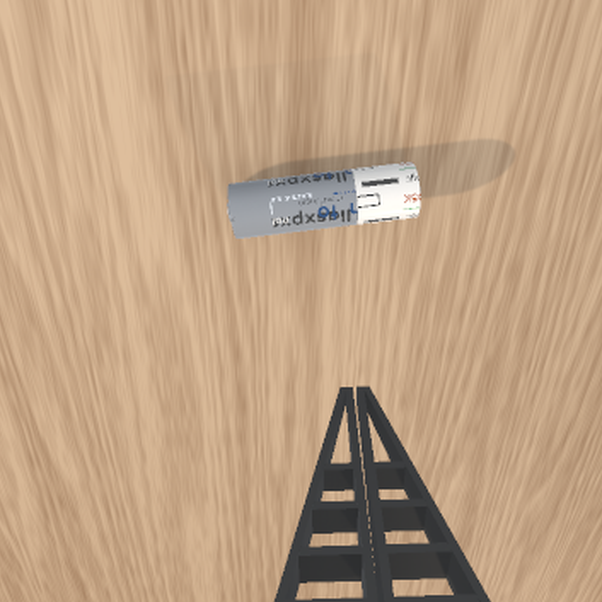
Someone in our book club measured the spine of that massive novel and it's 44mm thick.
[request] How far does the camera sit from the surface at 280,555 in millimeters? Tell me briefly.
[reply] I'd estimate 344mm.
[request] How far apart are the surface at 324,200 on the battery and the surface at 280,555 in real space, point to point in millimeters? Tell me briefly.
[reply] Close to 240mm.
